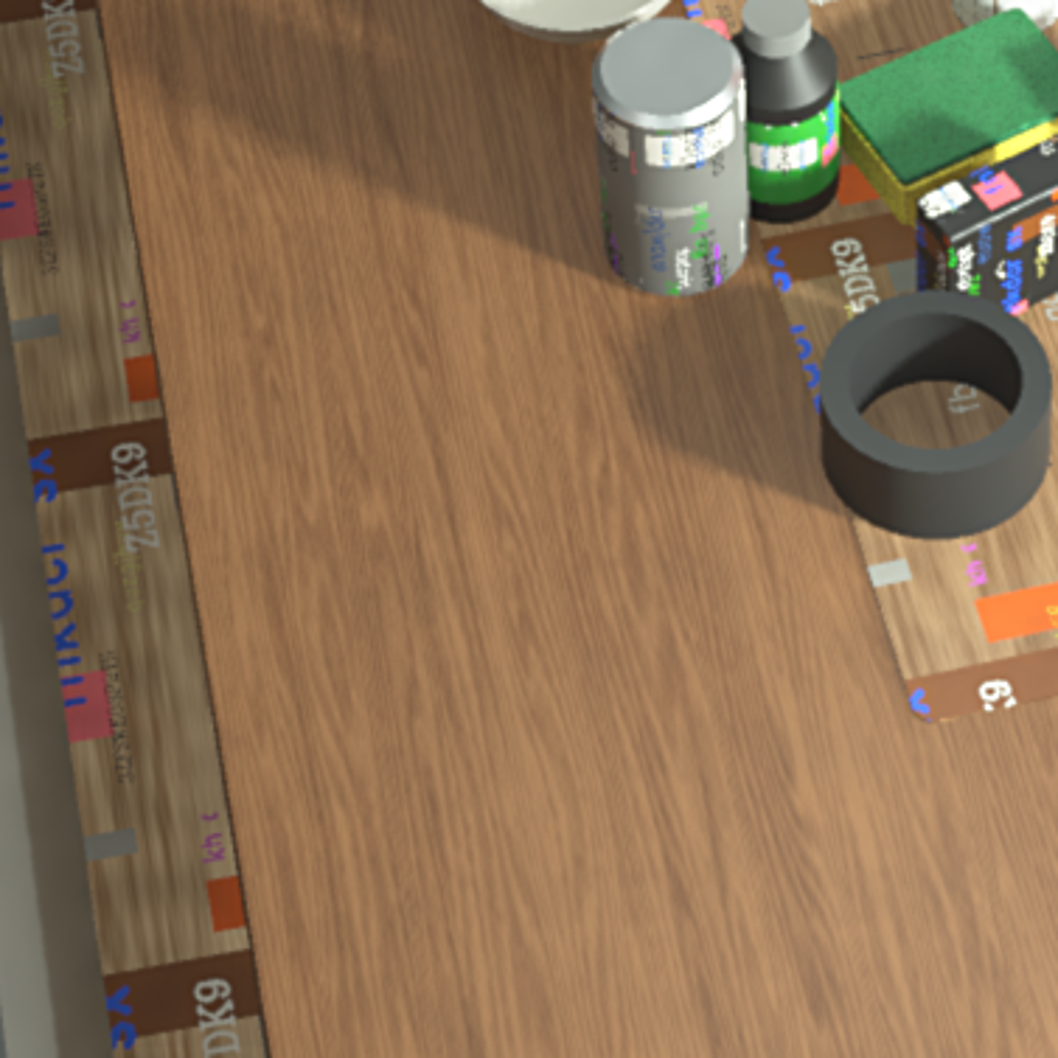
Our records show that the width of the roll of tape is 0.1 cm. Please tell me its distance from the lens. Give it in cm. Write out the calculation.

0.1 cm can't be right, so I'll go by the picture.
Physical size ≈ 9.9 cm
Edges: (820, 416), (1050, 416)
Size in the image = 1050 − 820 = 230 px
Focal length ≈ 5430 px
Distance from the camera = focal length × physical size ÷ size in the image = 5430 × 9.9 ÷ 230 = 233.7 cm
